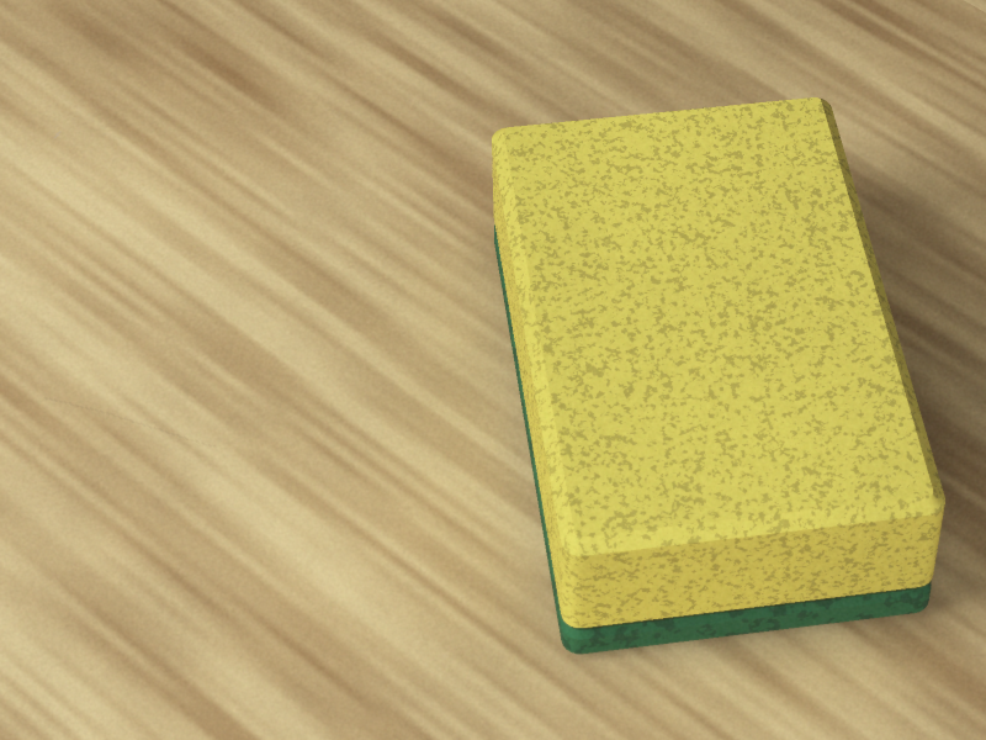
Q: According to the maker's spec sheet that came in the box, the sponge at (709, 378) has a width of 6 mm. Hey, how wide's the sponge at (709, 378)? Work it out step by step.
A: 6 mm can't be right, so I'll go by the picture.
Depth ≈ 43.8 cm
Edge pixels: (522, 401), (897, 339)
Apparent span = √((897 - 522)² + (401 - 339)²) = 380 px
Focal length ≈ 2790 px
True span = depth × apparent span / focal length = 43.8 × 380 / 2790 = 6.0 cm
